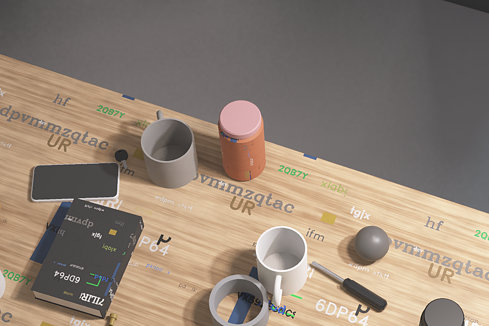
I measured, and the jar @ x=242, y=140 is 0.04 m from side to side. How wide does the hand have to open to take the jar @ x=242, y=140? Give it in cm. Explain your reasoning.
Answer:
True size = 4.0 cm (your figure)
So the width is 4.0 cm.
